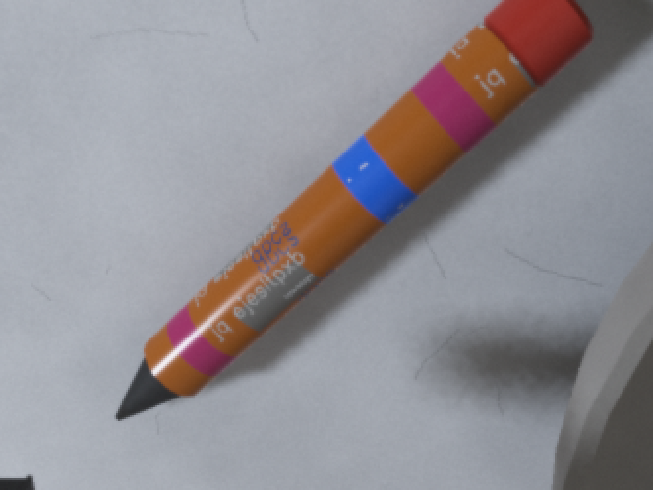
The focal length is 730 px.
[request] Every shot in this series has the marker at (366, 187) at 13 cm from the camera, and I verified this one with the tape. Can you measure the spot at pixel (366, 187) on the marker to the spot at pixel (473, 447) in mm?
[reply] 77
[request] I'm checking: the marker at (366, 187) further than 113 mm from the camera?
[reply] yes
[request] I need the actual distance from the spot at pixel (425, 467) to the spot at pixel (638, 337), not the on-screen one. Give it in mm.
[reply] 82
